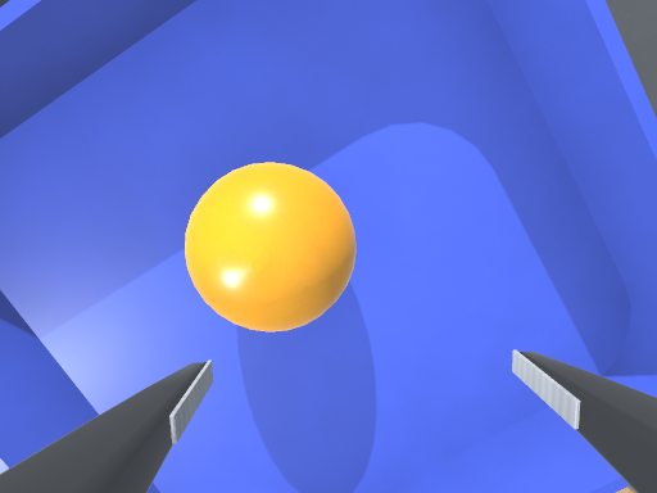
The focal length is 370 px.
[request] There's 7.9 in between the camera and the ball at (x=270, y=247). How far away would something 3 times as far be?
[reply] 23.7 in
